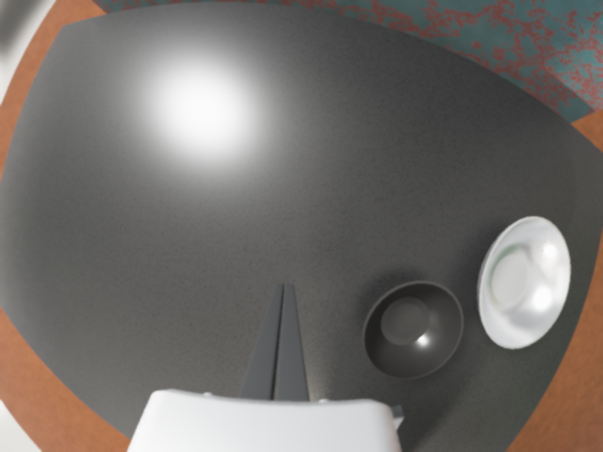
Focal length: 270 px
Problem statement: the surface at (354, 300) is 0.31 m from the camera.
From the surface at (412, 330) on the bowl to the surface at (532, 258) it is 0.2 m.
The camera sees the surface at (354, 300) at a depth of 0.31 m.
